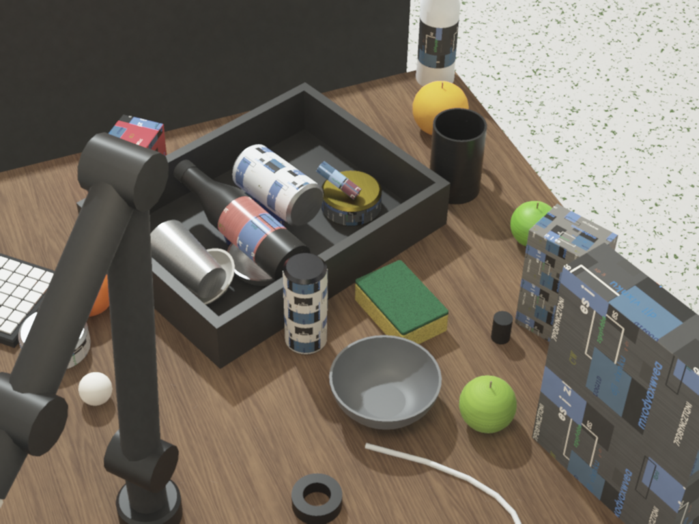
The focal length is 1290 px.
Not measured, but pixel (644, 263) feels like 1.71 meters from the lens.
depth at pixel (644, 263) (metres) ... 2.84
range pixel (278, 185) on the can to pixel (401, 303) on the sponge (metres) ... 0.24
